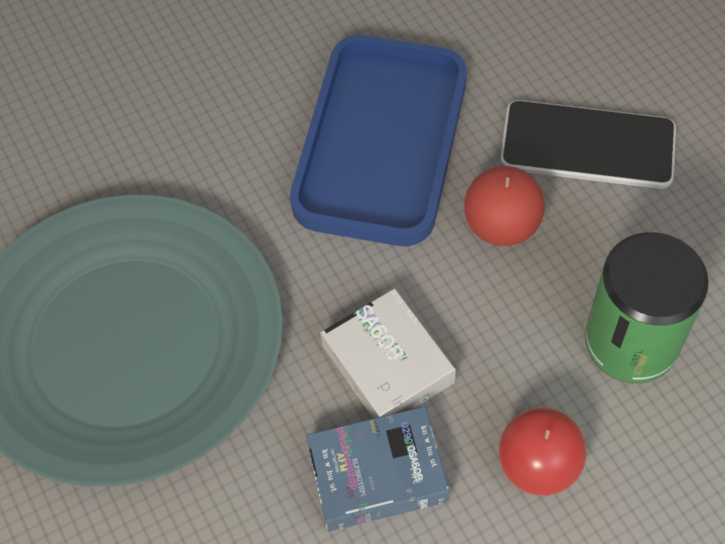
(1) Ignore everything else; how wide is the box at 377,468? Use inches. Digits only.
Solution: 3.5
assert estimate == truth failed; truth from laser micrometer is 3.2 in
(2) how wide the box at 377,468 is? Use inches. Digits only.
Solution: 3.2
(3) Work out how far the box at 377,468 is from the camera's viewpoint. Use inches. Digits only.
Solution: 30.2
